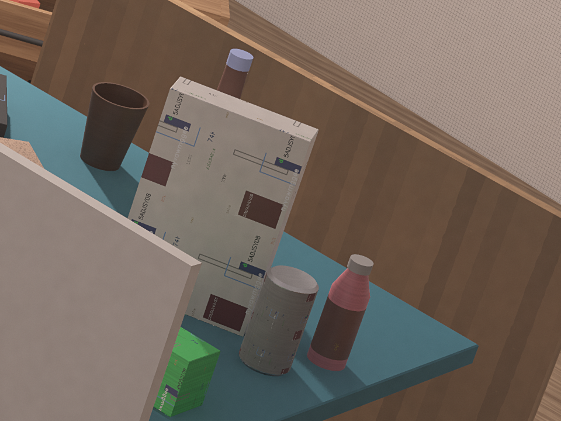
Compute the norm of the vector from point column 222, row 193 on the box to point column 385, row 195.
2 ft
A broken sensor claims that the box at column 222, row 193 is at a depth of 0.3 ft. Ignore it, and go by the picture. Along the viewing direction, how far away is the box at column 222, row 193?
13.4 ft
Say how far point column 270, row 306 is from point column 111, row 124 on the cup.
1.7 ft
